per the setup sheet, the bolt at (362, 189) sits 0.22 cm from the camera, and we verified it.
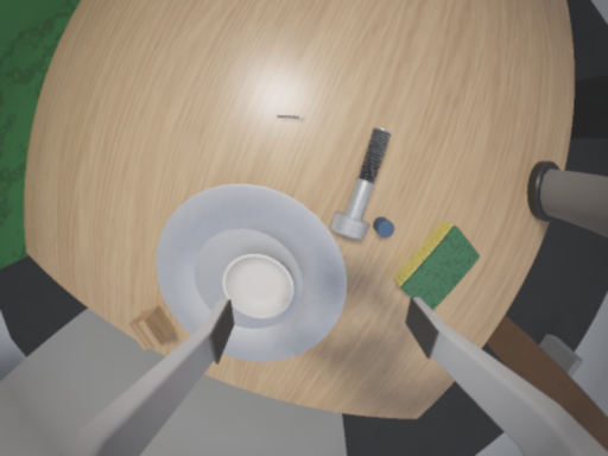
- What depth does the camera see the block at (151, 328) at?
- Approximately 0.253 m.
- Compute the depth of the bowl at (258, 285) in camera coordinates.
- Approximately 0.266 m.
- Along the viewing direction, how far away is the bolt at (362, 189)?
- I think there's been a mix-up: it looks like 0.219 m, not 0.22 cm.
